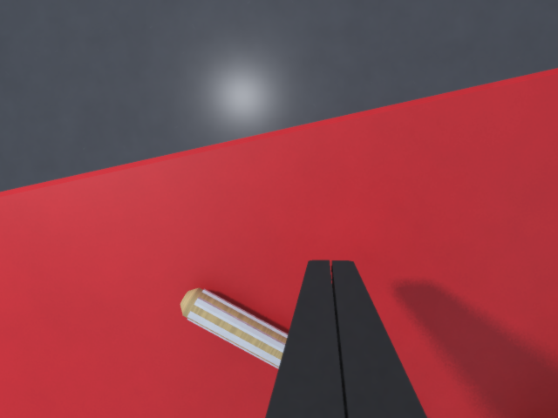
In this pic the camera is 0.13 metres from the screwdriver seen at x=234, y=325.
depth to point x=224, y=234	0.14 metres.
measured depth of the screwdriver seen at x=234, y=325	0.13 metres.
